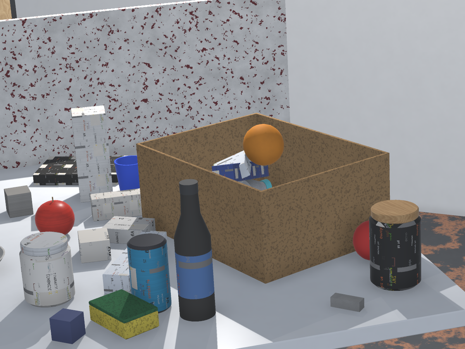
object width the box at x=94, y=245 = 0.06 meters.
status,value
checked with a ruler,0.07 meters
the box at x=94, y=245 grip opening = 0.07 meters.
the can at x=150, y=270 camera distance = 2.33 meters.
